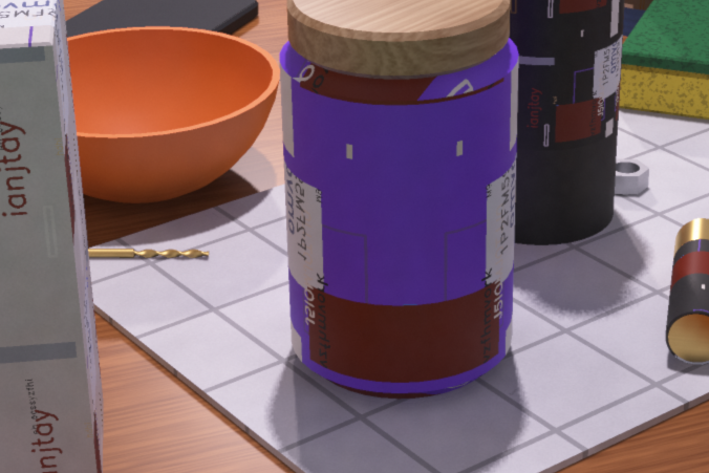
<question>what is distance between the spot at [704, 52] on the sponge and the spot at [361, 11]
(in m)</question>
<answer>0.28 meters</answer>
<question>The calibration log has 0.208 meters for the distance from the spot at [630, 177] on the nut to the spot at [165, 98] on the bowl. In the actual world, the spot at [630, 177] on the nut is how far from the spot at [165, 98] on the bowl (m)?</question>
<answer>0.208 meters</answer>
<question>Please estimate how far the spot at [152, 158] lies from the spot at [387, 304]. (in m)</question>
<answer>0.159 meters</answer>
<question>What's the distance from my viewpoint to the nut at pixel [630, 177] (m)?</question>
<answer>0.728 meters</answer>
